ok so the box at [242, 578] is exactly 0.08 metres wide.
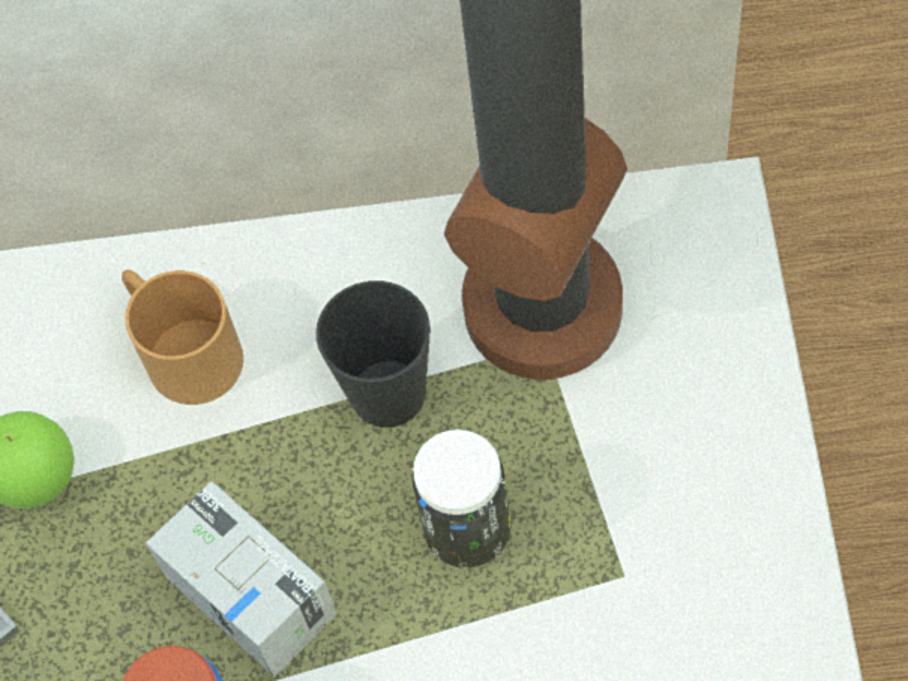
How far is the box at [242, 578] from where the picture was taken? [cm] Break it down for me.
Real size = 8.0 cm (from the question)
Edge pixels: (207, 615), (277, 539)
Size in the image = sqrt((277 - 207)**2 + (615 - 539)**2) = 103 px
Focal length ~ 1970 px
Distance from the camera = focal length * real size / size in the image = 1970 * 8.0 / 103 = 153.0 cm
